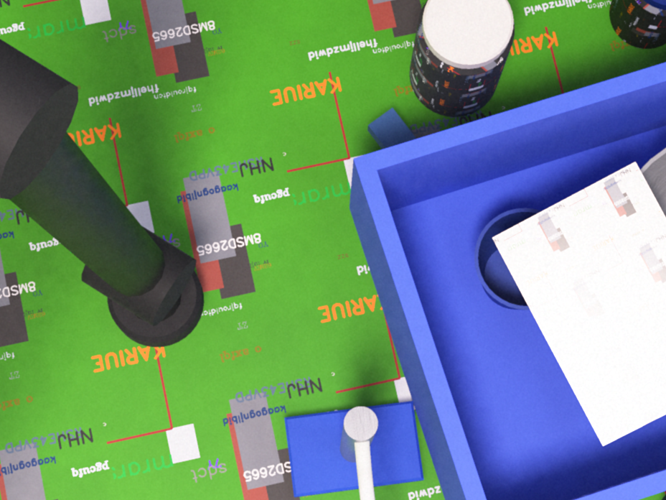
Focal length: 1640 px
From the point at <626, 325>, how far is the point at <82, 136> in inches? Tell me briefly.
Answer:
Looks like 19.2 inches.
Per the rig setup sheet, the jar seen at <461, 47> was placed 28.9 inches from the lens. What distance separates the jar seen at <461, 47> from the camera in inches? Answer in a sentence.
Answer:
The depth is 28.9 inches.
